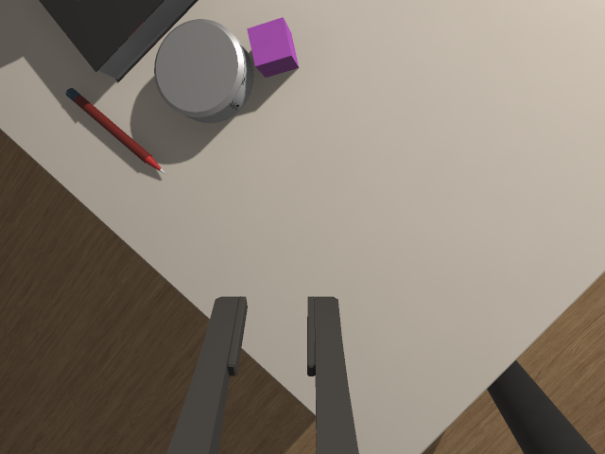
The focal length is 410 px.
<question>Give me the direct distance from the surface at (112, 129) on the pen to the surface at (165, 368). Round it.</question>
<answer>1.14 metres</answer>
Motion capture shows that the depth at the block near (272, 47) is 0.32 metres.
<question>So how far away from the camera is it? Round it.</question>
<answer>0.32 metres</answer>
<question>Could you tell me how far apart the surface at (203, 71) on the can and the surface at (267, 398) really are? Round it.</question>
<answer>1.08 metres</answer>
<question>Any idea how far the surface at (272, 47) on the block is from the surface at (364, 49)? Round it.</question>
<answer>0.08 metres</answer>
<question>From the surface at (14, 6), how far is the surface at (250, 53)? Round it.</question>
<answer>0.24 metres</answer>
